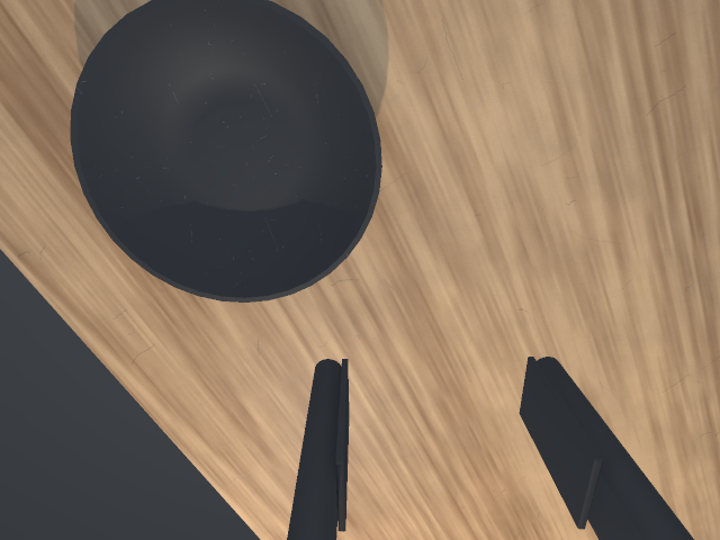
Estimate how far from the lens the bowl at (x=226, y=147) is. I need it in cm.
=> approx. 24 cm
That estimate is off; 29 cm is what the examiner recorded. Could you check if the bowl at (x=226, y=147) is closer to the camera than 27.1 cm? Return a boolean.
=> false
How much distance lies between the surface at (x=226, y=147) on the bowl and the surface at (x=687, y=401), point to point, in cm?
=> approx. 45.7 cm
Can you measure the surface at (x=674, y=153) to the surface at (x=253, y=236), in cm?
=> approx. 30.9 cm
